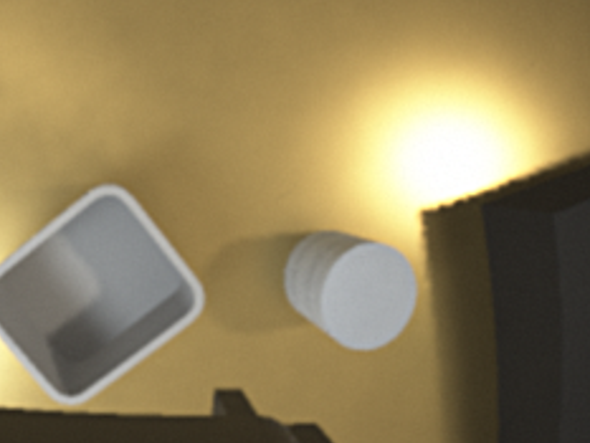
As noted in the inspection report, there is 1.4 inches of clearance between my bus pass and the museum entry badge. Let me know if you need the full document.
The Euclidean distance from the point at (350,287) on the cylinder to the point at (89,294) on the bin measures 6.1 inches.
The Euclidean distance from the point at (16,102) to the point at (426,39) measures 11.1 inches.
